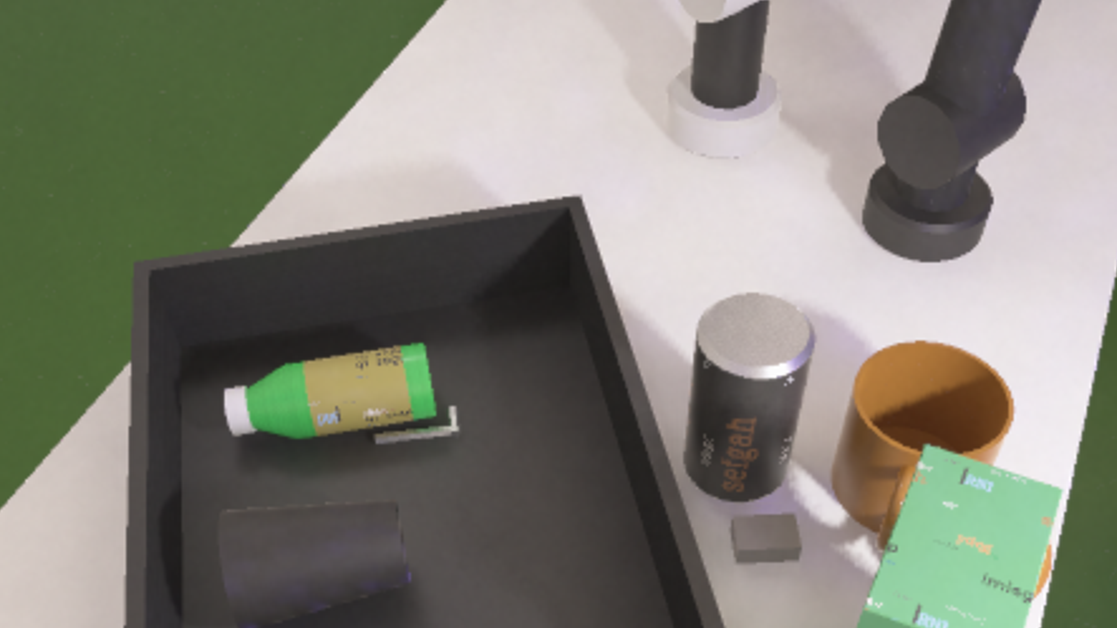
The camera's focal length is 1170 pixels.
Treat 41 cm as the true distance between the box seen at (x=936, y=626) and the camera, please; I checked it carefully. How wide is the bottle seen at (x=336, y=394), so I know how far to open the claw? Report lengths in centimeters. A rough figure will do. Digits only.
4
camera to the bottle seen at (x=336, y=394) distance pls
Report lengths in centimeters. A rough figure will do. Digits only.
61
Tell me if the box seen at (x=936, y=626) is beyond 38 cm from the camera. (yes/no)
yes
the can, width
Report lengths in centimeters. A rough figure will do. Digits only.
5
